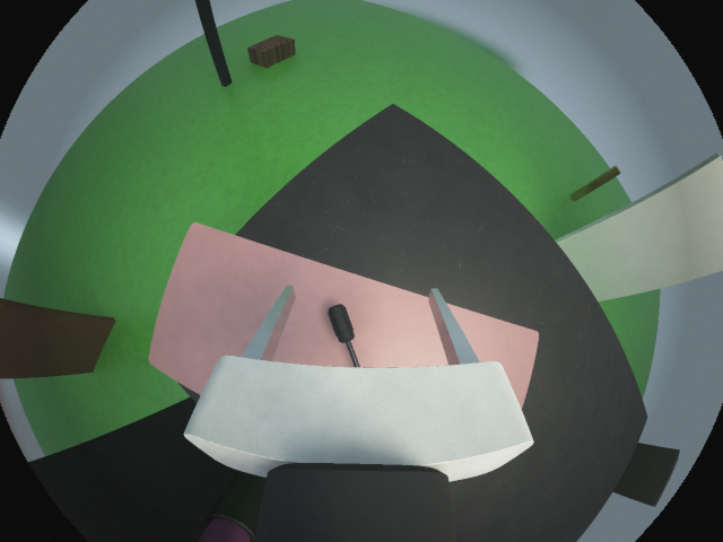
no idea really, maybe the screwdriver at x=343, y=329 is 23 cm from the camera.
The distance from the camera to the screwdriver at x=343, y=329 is 28 cm.
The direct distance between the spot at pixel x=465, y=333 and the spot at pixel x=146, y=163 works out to 238 cm.
